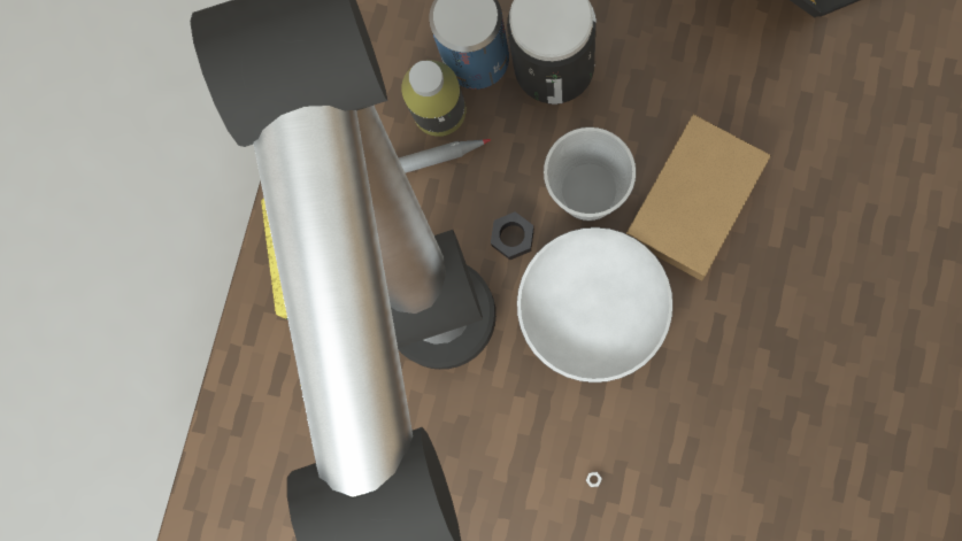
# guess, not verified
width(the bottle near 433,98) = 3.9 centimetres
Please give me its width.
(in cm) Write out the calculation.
Depth ~ 113.2 cm
Edges: (409, 110), (458, 85)
Span in the image = sqrt((458 - 409)**2 + (110 - 85)**2) = 55 px
Focal length ~ 1230 px
Real span = depth * span in the image / focal length = 113.2 * 55 / 1230 = 5.1 cm
